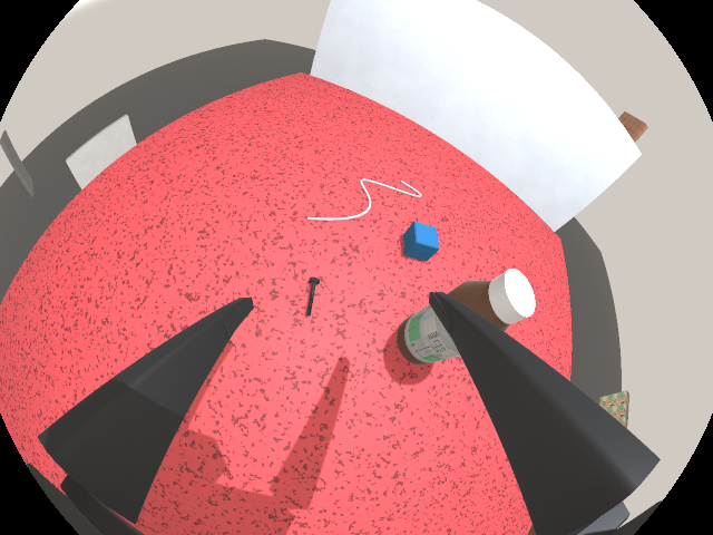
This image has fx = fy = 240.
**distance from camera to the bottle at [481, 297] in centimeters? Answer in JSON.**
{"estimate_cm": 12.6}

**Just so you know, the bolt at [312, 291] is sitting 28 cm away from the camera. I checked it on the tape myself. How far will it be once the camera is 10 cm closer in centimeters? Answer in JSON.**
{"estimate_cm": 18}

